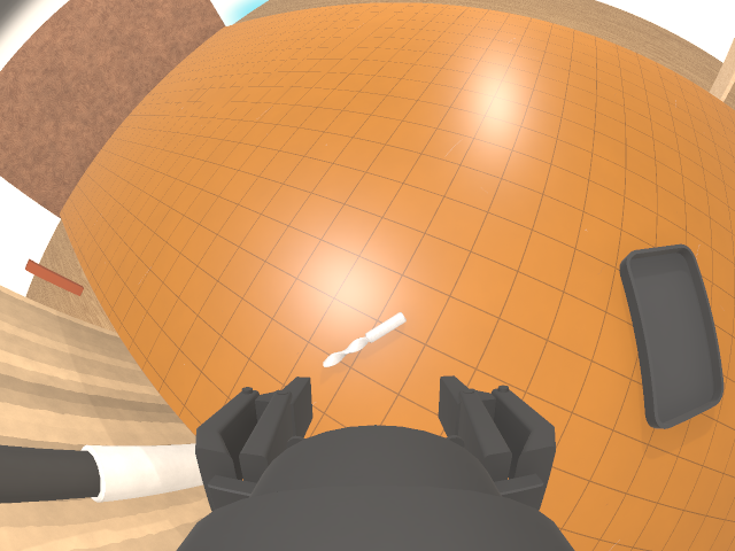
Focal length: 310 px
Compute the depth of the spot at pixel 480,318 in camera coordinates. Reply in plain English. 250 mm or so.
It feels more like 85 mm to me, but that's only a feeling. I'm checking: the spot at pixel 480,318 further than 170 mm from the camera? yes
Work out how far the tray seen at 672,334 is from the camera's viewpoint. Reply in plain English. About 188 mm.
